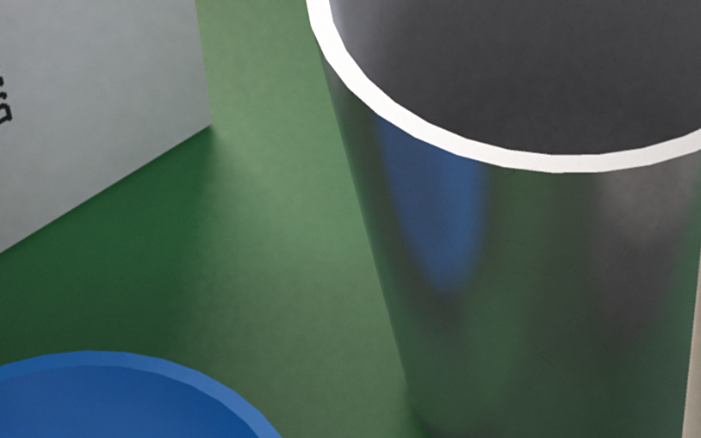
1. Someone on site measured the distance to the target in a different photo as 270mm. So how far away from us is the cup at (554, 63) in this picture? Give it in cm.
38.8
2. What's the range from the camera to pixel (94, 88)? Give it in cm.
41.7
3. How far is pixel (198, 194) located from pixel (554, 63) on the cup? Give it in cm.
8.1
